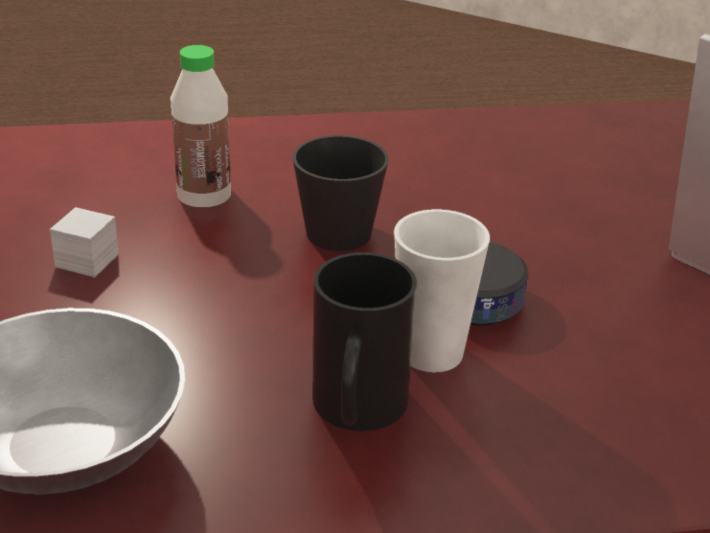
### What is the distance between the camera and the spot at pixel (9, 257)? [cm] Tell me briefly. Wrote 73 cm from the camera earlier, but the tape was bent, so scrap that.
I'd say 99 cm.

